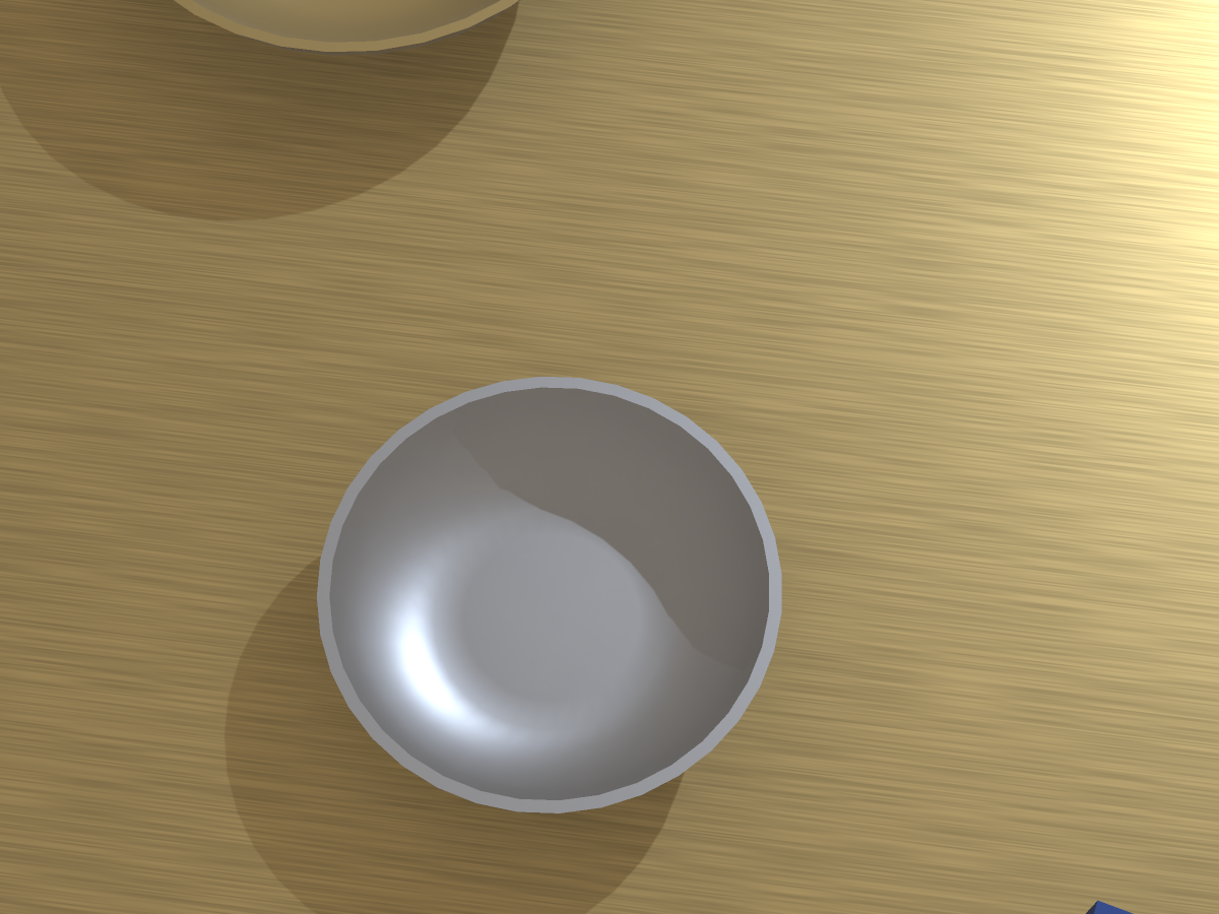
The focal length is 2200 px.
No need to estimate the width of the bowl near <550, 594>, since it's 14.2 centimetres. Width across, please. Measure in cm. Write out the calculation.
Actual size = 14.2 cm (your figure)
So the width is 14.2 cm.
